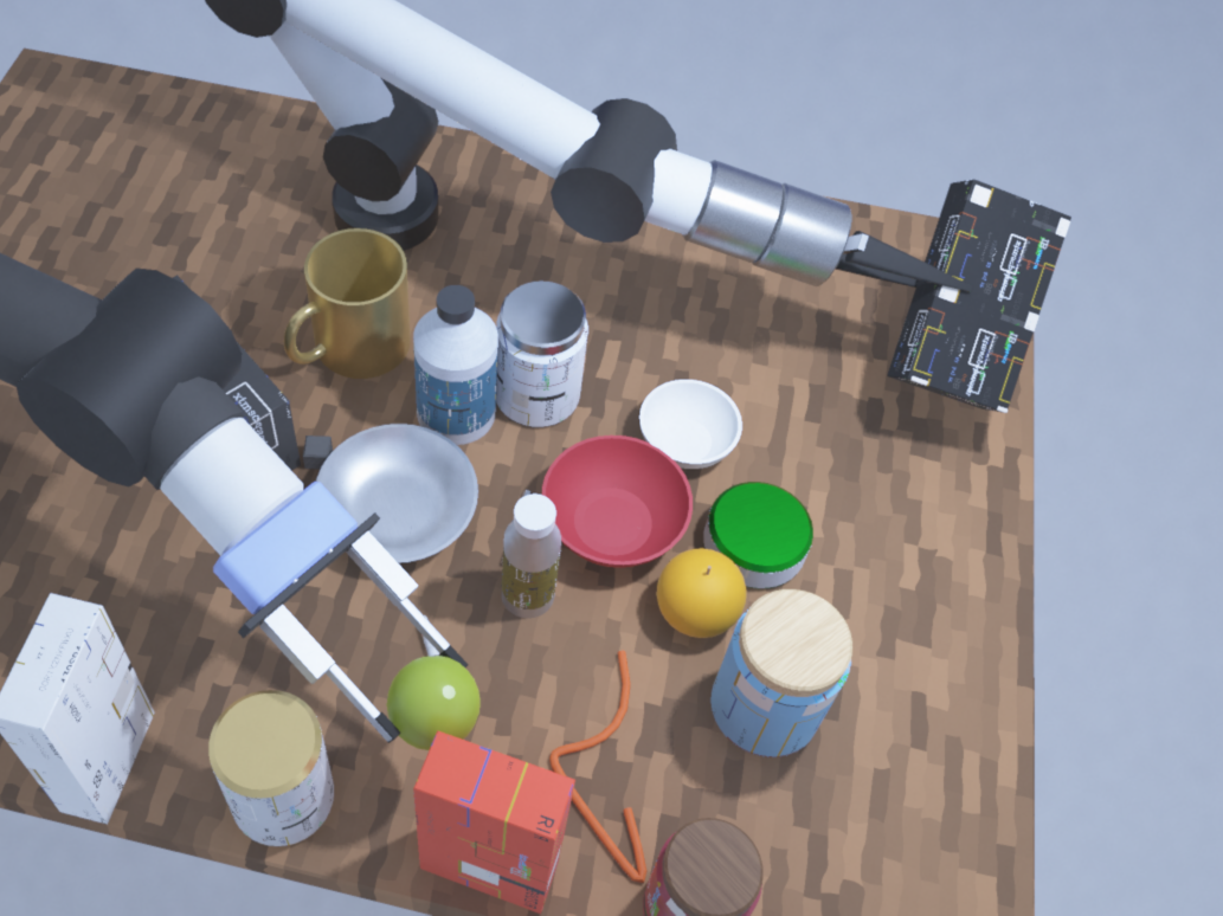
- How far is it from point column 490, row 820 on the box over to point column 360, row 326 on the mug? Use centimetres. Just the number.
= 46.8
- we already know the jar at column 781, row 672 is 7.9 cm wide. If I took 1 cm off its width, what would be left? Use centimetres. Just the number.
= 6.9
